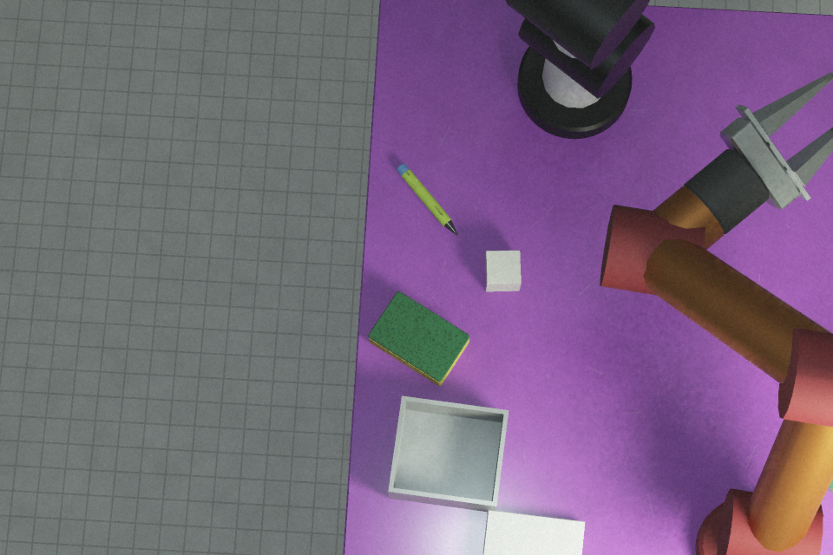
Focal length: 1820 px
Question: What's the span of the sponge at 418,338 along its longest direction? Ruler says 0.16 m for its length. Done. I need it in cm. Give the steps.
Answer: Real size = 16.0 cm (as stated)
So the length is 16.0 cm.
